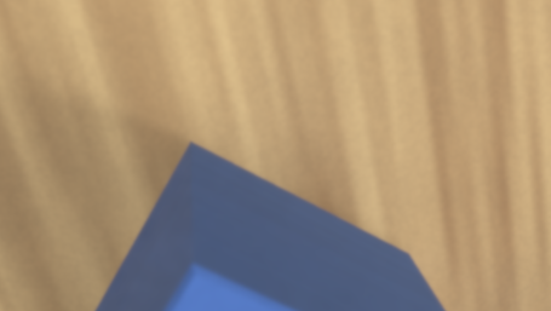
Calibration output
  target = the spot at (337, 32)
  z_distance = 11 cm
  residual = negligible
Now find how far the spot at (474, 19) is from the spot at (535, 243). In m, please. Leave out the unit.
0.043
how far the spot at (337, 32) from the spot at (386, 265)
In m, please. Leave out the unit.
0.037
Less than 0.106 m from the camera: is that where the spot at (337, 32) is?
no
